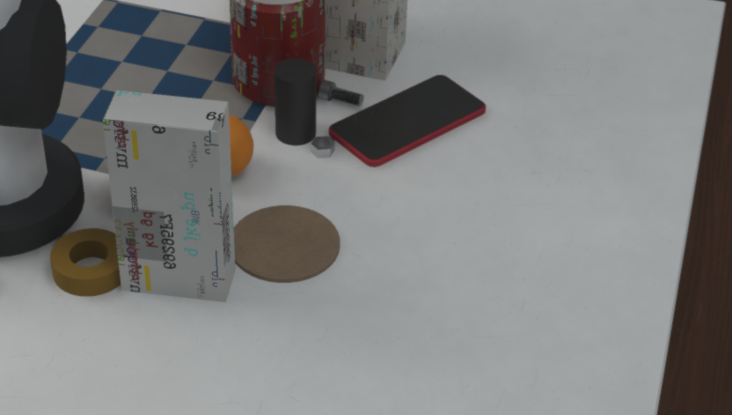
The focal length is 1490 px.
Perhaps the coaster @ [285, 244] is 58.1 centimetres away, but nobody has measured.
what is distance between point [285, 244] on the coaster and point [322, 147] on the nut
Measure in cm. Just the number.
12.9
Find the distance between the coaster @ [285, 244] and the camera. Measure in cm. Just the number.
125.8
